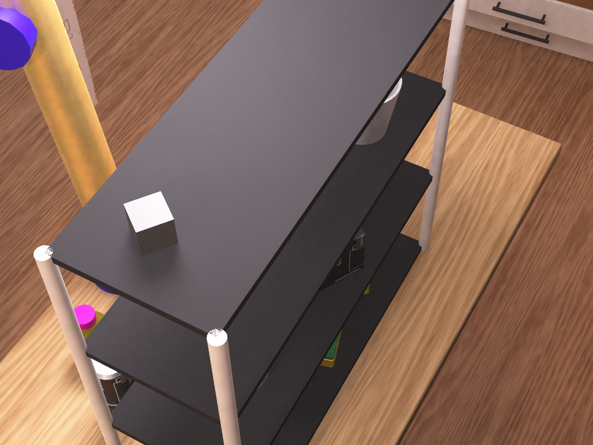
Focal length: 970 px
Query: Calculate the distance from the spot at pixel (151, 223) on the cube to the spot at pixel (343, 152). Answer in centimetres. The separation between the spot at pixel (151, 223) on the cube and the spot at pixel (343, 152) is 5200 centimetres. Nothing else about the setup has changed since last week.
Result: I think there's been a mix-up: it looks like 20 centimetres, not 5200 centimetres.
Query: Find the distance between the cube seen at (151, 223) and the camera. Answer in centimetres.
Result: 81.3 centimetres
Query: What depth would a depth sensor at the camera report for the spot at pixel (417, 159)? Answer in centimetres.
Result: 155.2 centimetres
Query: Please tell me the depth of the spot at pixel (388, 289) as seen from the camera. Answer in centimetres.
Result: 138.8 centimetres
